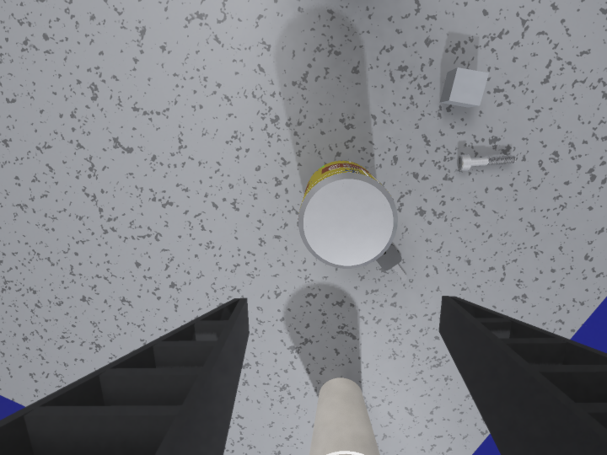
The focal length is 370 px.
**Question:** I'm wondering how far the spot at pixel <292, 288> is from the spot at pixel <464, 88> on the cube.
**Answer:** approx. 0.256 metres

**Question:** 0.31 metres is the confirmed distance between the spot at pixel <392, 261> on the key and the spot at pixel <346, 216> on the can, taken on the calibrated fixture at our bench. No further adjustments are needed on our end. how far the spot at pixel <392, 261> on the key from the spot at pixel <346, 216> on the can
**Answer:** 0.31 metres

